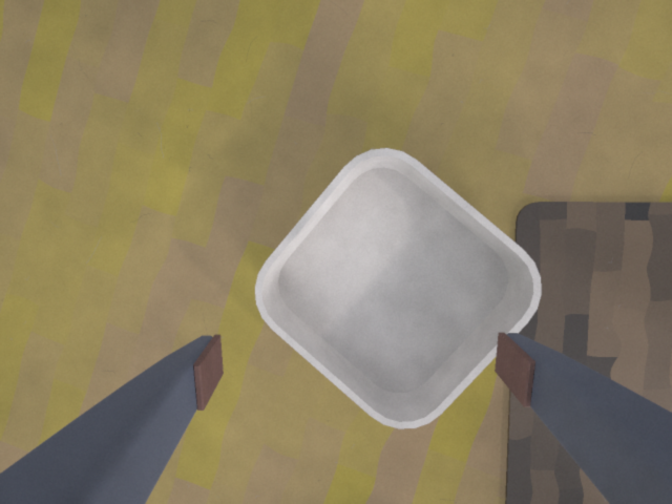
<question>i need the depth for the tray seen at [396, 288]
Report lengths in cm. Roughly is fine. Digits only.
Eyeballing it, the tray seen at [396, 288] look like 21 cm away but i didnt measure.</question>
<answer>23</answer>
